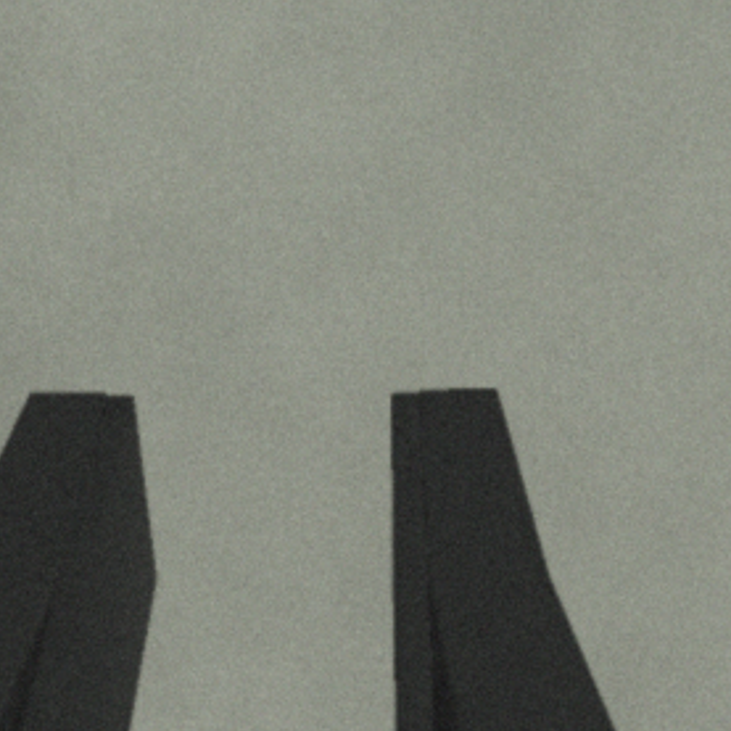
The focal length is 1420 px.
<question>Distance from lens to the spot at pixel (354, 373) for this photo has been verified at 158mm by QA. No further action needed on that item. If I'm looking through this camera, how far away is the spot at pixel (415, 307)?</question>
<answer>The scene depth at the spot at pixel (415, 307) is 155mm.</answer>
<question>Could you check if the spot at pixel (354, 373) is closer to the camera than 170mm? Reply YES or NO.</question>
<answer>YES</answer>
